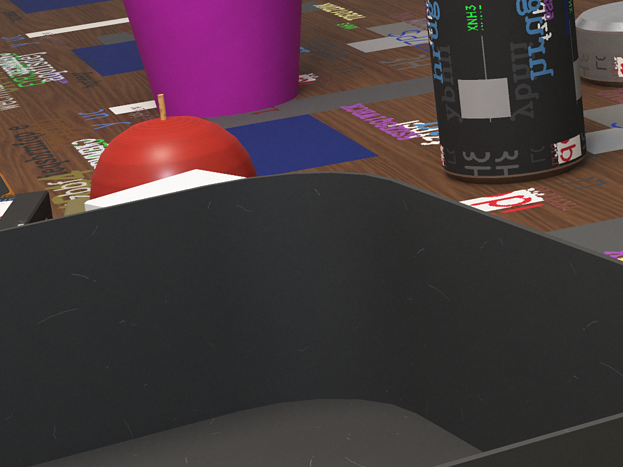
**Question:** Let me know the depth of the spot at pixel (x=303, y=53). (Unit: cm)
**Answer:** 131.2 centimeters

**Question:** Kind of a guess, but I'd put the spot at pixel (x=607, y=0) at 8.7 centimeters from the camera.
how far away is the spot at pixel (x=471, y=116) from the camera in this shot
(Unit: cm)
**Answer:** 90.6 centimeters

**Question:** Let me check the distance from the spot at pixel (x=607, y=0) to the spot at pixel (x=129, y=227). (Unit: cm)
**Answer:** 80.1 centimeters

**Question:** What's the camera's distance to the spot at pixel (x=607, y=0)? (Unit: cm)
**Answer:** 137 centimeters

